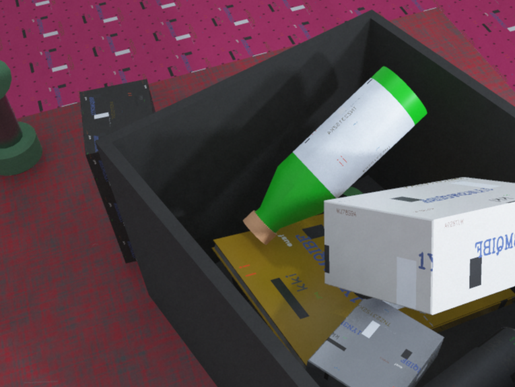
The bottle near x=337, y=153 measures 5 centimetres across.
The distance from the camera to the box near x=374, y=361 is 55 centimetres.
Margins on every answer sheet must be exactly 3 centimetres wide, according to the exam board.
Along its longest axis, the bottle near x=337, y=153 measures 18 centimetres.
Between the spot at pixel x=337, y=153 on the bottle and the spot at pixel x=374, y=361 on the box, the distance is 18 centimetres.
